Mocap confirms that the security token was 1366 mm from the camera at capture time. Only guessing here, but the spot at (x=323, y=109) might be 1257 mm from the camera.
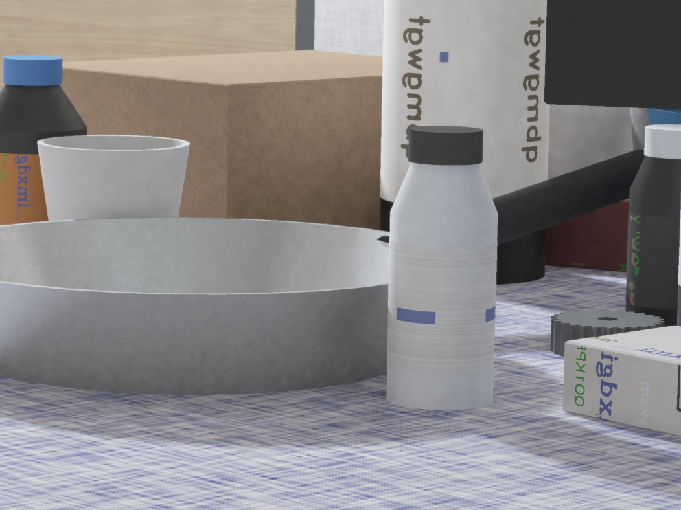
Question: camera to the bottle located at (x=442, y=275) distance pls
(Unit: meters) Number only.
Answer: 1.126

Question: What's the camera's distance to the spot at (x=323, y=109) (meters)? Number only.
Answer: 1.559

